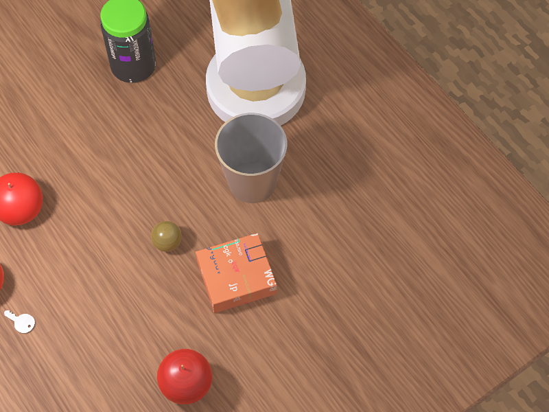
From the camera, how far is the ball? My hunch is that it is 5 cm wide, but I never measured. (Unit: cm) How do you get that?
Actual span ~ 3.9 cm
Edge pixels: (151, 236), (181, 236)
Span in pixels = 181 - 151 = 30 px
Focal length ~ 1140 px
Depth = focal length * actual span / span in pixels = 1140 * 3.9 / 30 = 148.2 cm
